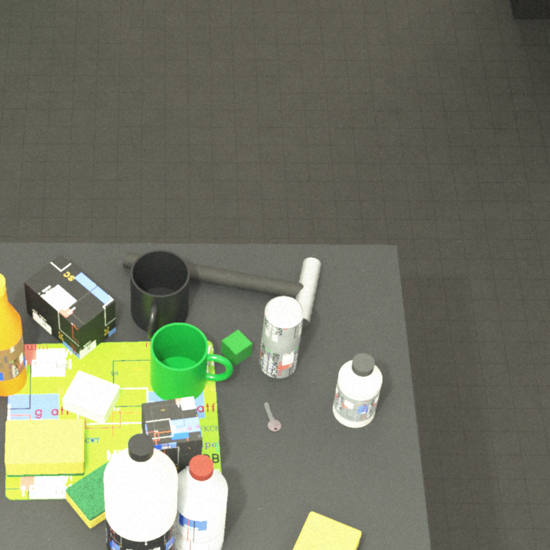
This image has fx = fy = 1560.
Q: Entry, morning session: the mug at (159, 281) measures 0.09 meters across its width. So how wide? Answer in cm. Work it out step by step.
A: True span = 9.0 cm, as given
Answer: 9.0 cm
